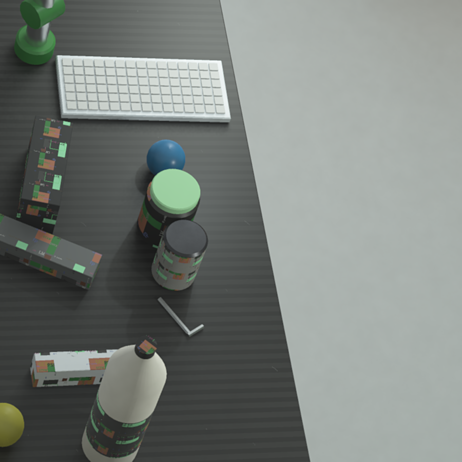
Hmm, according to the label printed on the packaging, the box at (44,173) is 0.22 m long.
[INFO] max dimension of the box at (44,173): 0.22 m
